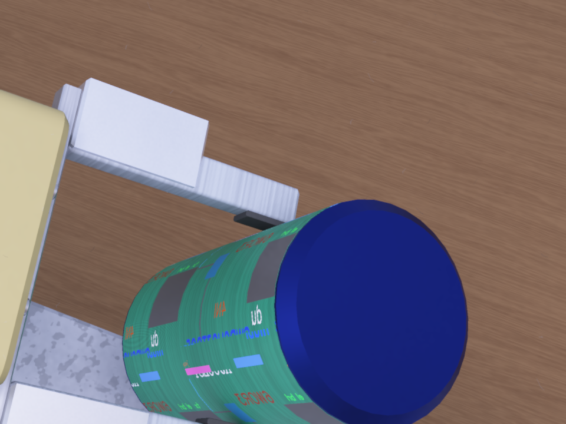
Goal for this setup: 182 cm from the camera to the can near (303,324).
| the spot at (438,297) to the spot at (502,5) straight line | 125 cm |
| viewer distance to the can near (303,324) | 29 cm |
